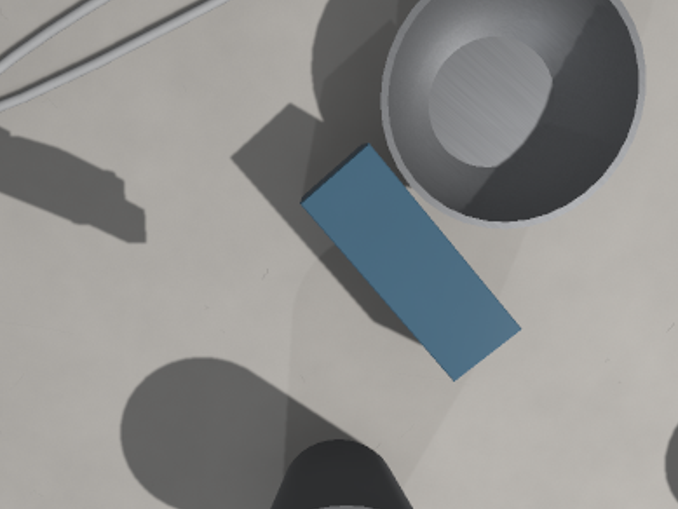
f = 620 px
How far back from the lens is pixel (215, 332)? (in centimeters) Close to 31.5 centimetres.
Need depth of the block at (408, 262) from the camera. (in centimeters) 26.9 centimetres.
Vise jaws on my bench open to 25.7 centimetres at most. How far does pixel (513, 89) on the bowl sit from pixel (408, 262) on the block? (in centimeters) 9.8 centimetres
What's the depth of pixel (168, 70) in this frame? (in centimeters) 29.4 centimetres, roughly.
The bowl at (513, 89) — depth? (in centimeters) The bowl at (513, 89) sits about 29.7 centimetres away.
